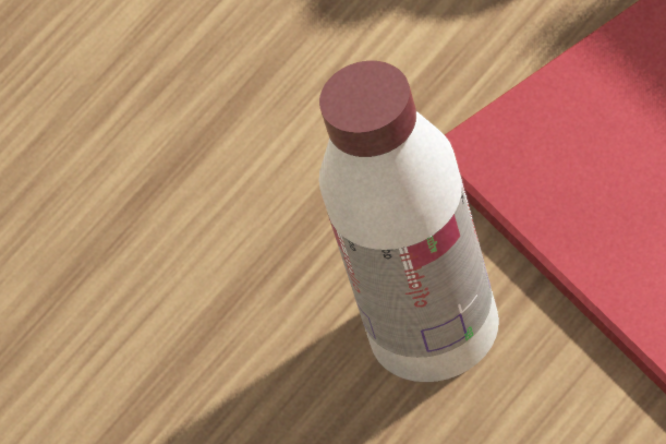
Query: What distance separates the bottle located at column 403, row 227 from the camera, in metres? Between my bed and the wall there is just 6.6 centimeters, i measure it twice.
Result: 1.26m
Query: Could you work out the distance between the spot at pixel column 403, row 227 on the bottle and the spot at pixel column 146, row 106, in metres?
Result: 0.2m
